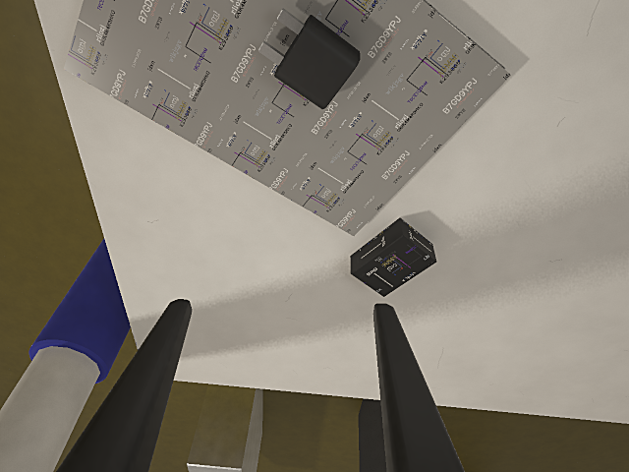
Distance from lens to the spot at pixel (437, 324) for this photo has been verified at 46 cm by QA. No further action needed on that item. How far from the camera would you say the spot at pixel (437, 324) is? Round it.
46 cm

